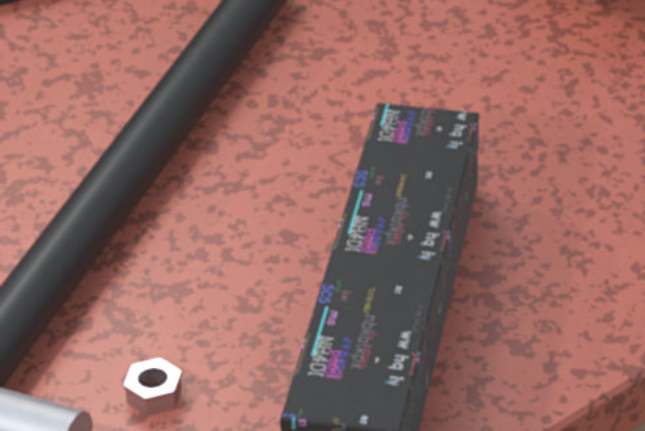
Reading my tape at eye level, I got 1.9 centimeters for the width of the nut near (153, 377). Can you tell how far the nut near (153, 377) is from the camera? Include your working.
Real size = 1.9 cm (from the question)
Endpoints: (126, 394), (181, 380)
Size in the image = √((181 − 126)² + (394 − 380)²) = 57 px
Focal length ≈ 2290 px
Distance from the camera = focal length × real size / size in the image = 2290 × 1.9 / 57 = 76.3 cm
